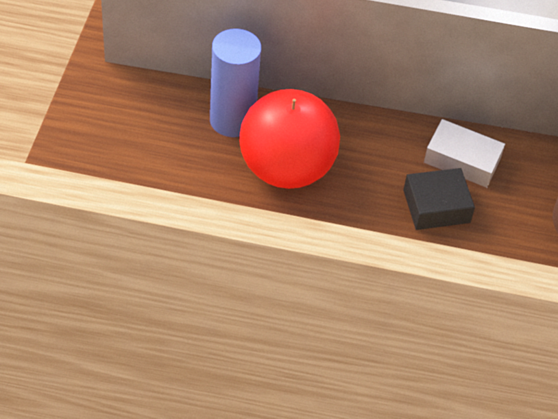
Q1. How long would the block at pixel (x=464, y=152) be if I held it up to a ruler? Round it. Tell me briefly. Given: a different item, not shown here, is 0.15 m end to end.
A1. It comes to about 0.06 m.

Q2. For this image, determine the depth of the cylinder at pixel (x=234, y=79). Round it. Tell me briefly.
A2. Looks like 1 m.

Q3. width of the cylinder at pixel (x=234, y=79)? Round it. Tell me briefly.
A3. 0.04 m or so.

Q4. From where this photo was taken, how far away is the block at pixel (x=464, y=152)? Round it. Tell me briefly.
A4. Roughly 1.05 m from the viewpoint.

